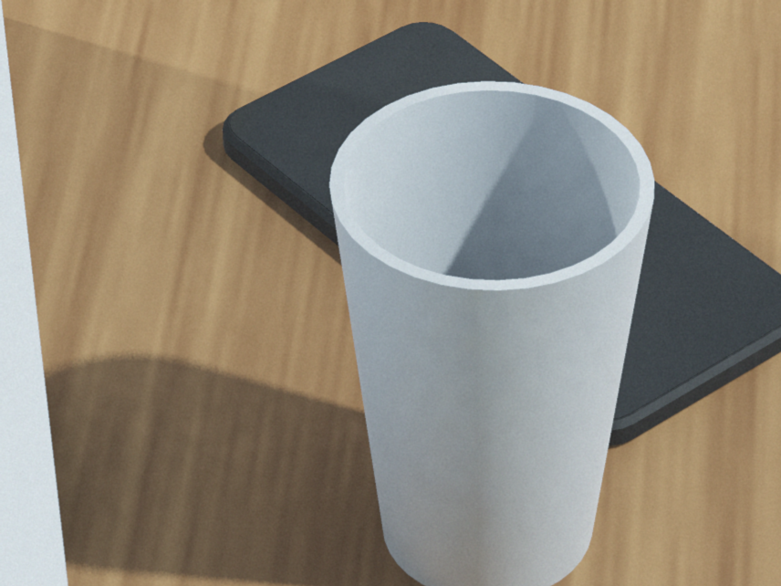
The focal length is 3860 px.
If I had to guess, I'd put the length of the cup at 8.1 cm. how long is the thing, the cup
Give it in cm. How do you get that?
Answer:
Distance from the camera: about 85.5 cm
Opposite edges: (476, 82), (553, 583)
Size in pixels = sqrt((553 - 476)^2 + (583 - 82)^2) = 507 px
Actual size = distance from the camera * size in pixels / focal length = 85.5 * 507 / 3860 = 11.2 cm
